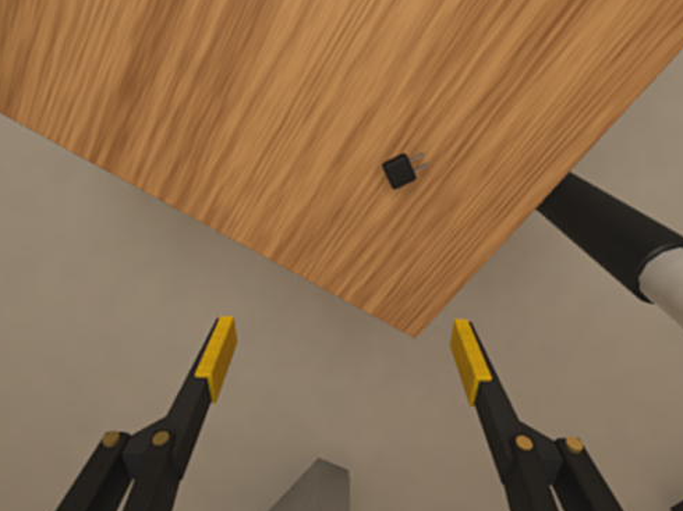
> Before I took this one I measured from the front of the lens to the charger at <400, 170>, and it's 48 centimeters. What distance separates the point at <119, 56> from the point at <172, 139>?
Straight line: 9.7 centimeters.
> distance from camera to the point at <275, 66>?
44.6 centimeters from the camera.
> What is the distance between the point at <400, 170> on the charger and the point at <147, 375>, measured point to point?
Straight line: 144.4 centimeters.
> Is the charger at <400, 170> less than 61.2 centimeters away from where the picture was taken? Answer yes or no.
yes
